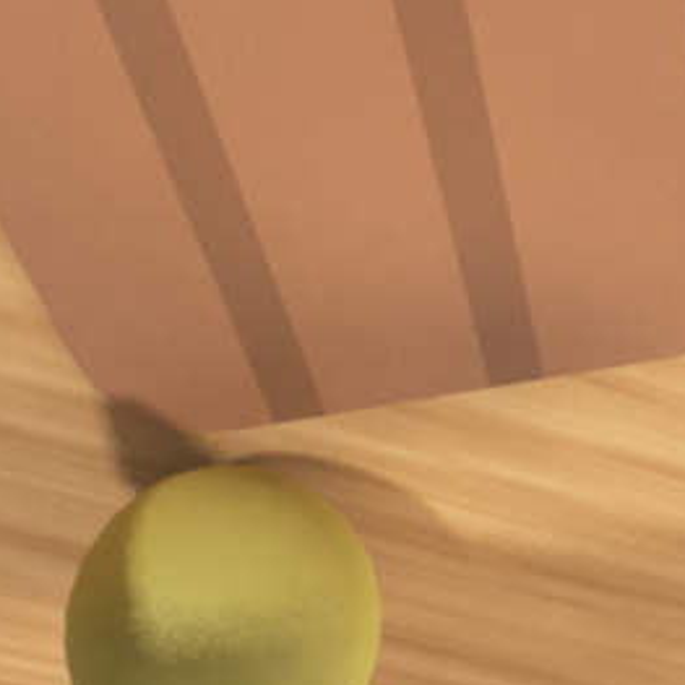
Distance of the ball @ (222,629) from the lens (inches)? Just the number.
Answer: 4.7
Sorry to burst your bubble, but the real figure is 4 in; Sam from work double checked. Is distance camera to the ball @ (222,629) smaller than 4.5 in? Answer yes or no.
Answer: Yes.
